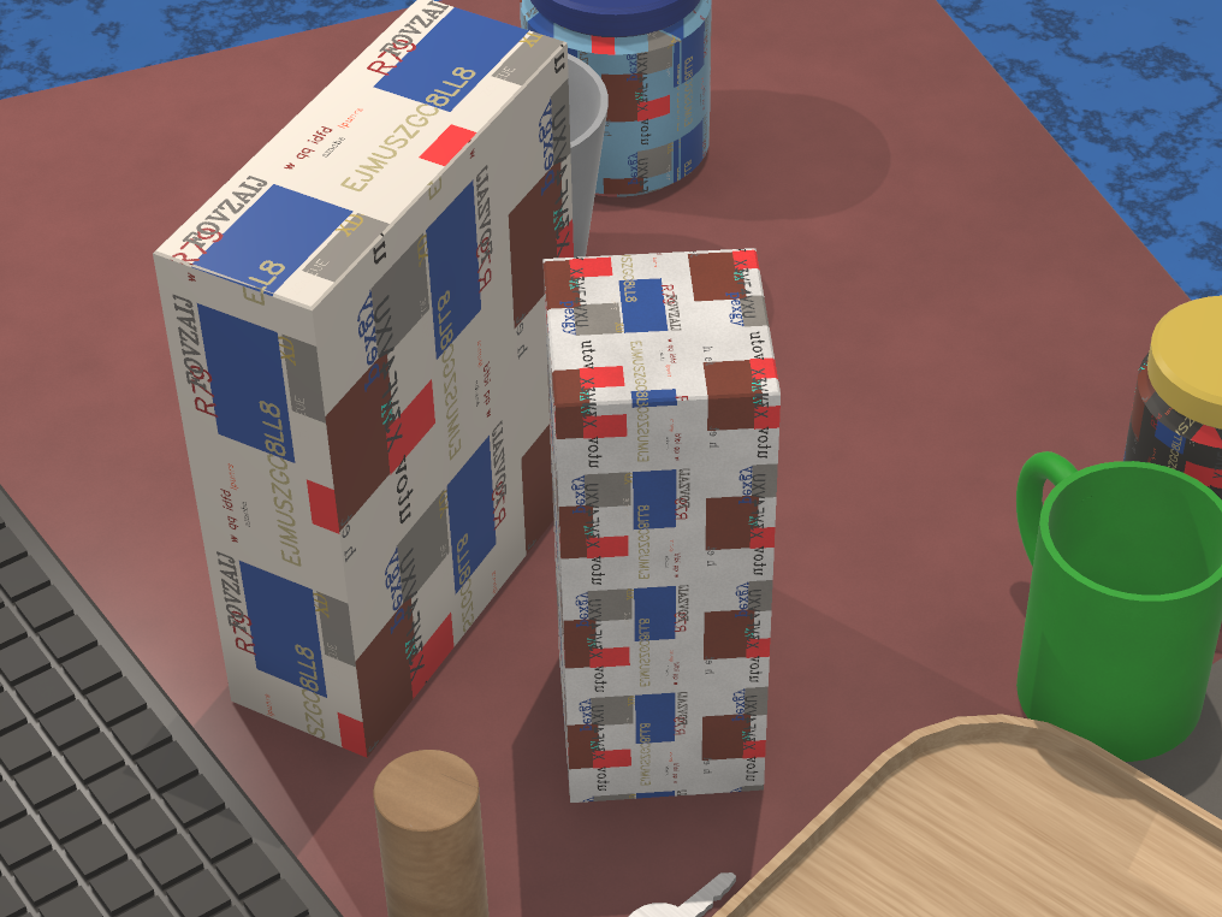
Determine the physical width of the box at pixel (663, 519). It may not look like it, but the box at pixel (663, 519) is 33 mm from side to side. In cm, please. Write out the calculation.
Physical size = 3.3 cm (from the question)
No estimate is needed, so the answer is 3.3 cm.
